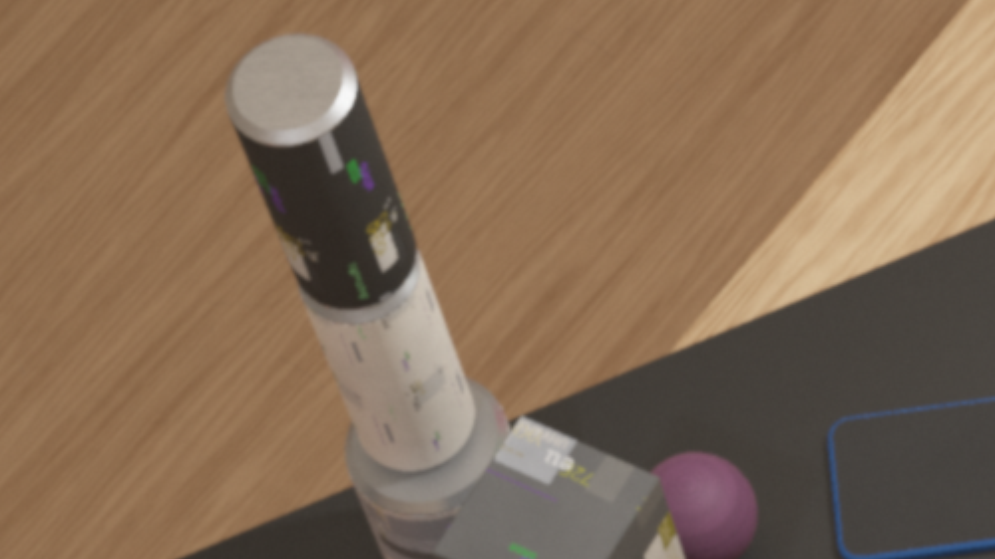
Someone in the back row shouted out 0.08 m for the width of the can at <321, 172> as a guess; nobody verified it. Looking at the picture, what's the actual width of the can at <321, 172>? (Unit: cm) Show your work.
Distance ≈ 195.9 cm
Edge pixels: (263, 196), (381, 148)
Apparent span = √((381 − 263)² + (196 − 148)²) = 127 px
Focal length ≈ 4850 px
True span = distance × apparent span / focal length = 195.9 × 127 / 4850 = 5.1 cm
